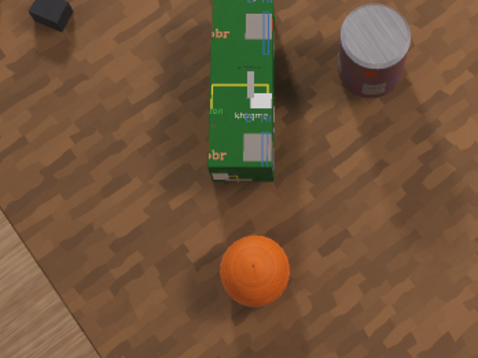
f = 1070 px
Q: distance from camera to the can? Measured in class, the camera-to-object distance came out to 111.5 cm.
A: Relative to the camera, the can sits at a depth of 111.5 cm.
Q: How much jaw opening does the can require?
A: Measured across, the can comes to 6.8 cm.
